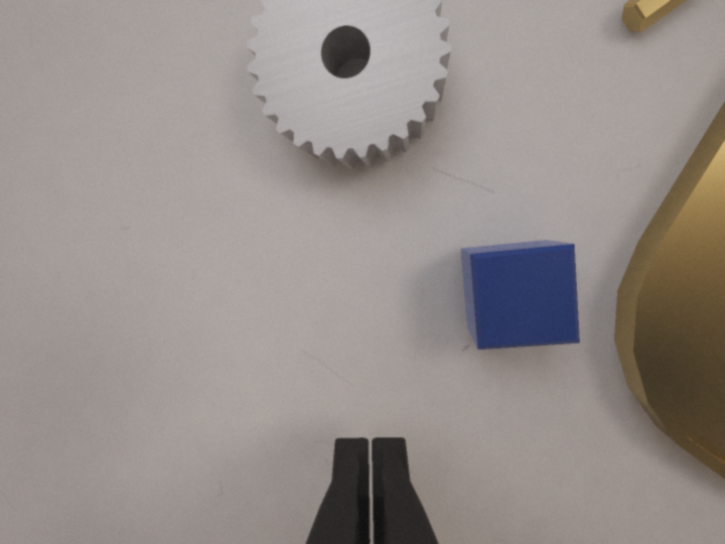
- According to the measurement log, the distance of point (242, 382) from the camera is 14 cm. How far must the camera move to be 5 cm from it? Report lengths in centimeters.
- 9 cm
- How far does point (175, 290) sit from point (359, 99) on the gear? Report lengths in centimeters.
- 8.6 cm
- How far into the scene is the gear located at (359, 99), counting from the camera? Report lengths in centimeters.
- 10.4 cm
